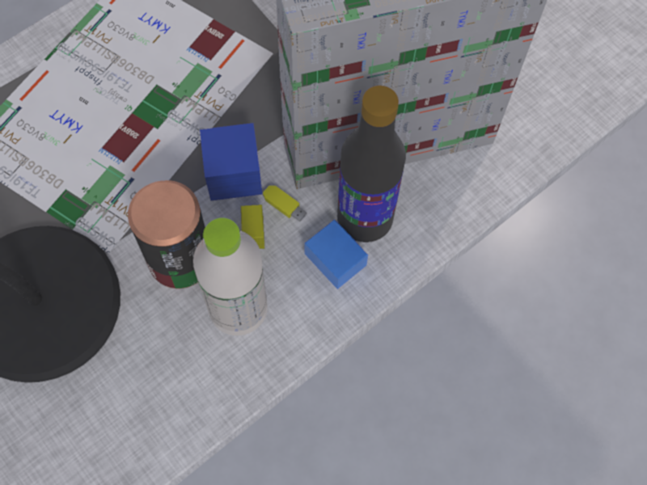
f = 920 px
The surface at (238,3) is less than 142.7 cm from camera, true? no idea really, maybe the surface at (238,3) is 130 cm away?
Yes
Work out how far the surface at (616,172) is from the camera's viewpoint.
169.9 cm
